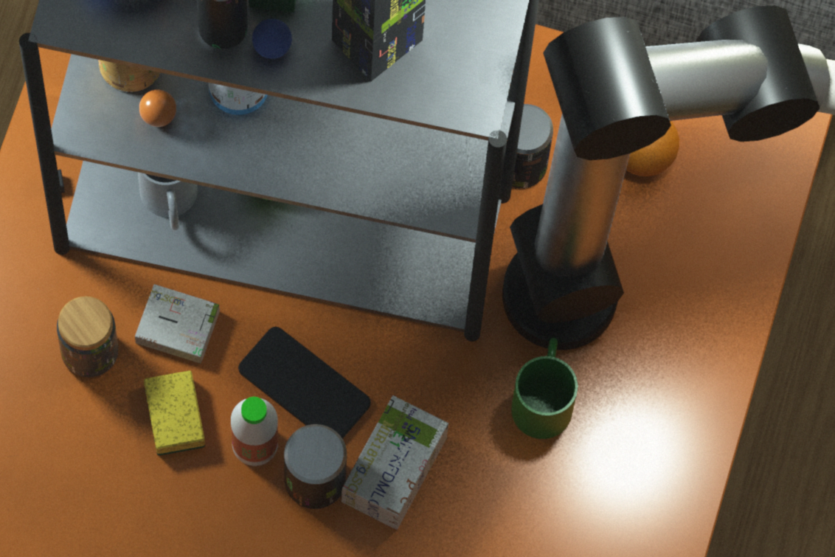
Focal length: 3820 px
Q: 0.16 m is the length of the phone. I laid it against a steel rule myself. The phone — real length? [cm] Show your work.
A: Actual size ≈ 16.0 cm, as given
No estimate is needed, so the answer is 16.0 cm.
